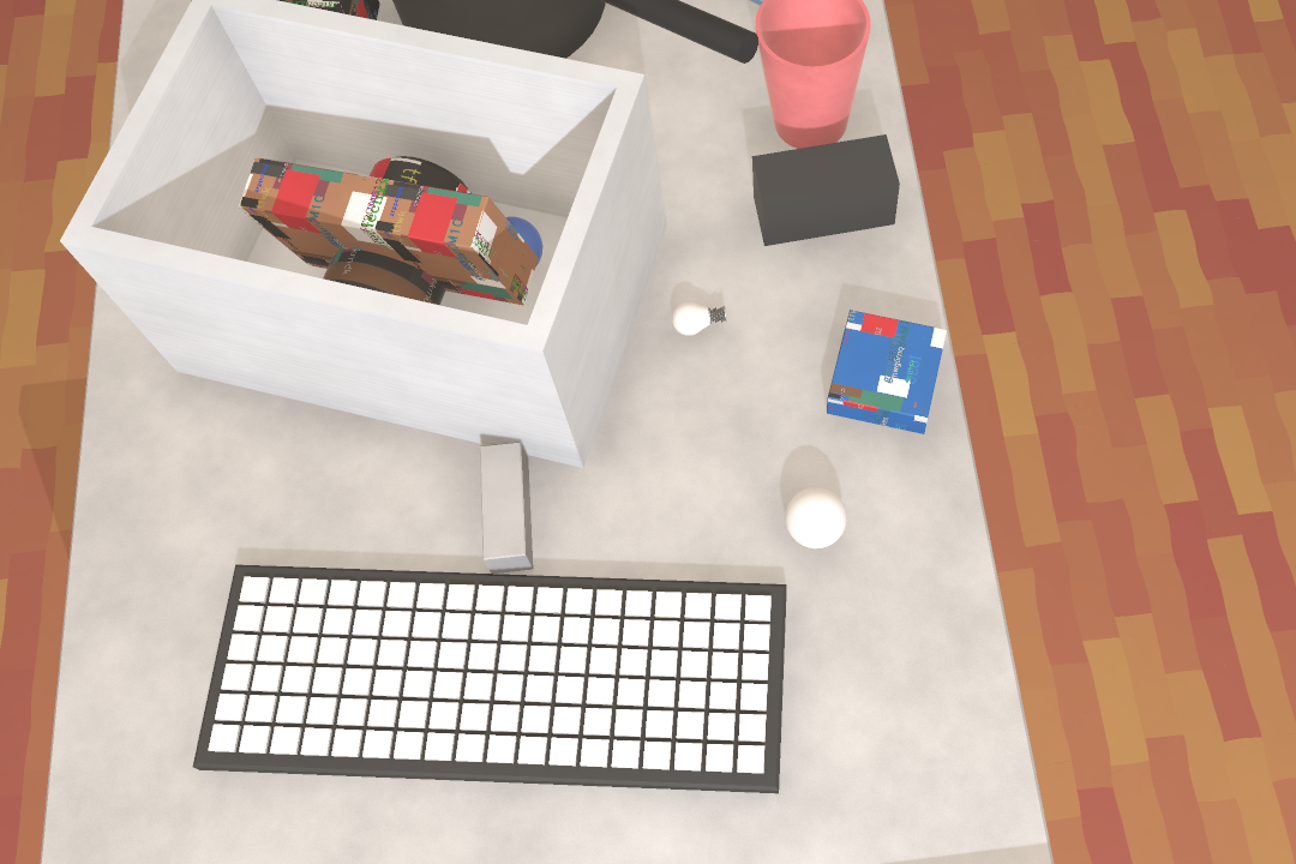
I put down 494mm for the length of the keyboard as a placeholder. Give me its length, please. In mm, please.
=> 356
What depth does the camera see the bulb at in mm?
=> 954
